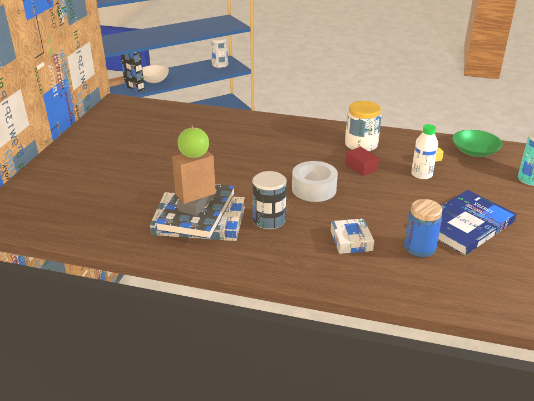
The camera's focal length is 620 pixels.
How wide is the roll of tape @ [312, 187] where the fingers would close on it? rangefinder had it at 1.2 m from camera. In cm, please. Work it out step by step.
Depth: about 120.0 cm (given)
Edge pixels: (292, 181), (336, 181)
Apparent size = 336 - 292 = 44 px
True size = depth * apparent size / focal length = 120.0 * 44 / 620 = 8.5 cm
